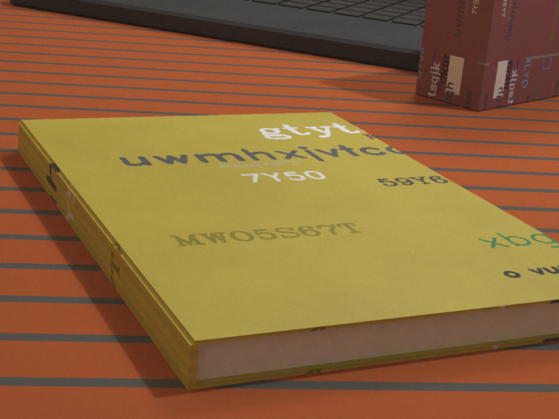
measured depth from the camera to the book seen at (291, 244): 29.7 cm.
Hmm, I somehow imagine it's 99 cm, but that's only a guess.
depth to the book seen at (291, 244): 29.7 cm.
